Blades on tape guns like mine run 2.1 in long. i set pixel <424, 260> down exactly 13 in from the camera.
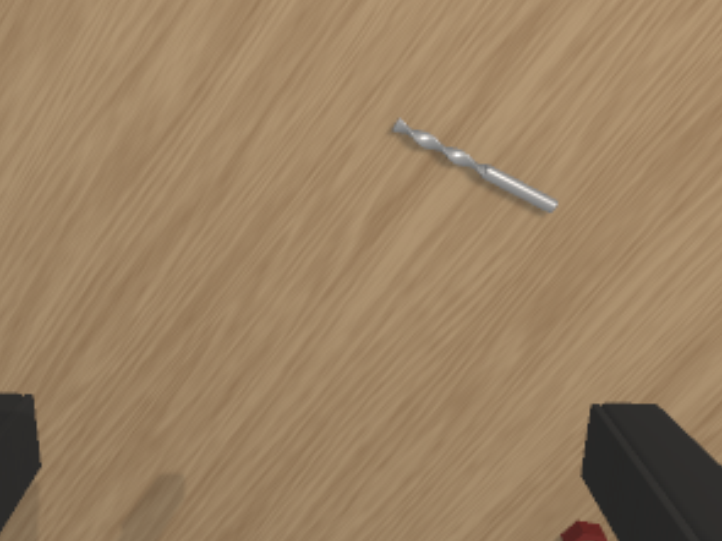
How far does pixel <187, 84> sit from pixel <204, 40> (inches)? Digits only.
0.7
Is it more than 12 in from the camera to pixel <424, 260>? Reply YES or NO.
YES
